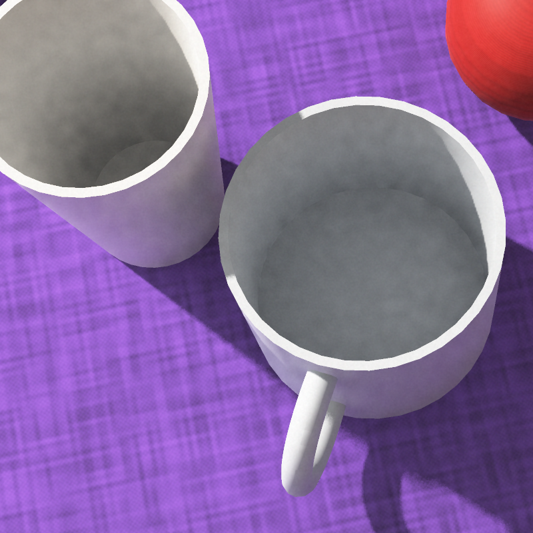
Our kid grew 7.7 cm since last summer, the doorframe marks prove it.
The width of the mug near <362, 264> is 8.4 cm.
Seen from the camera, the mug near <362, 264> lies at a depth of 52.6 cm.
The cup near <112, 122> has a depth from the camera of 51.9 cm.
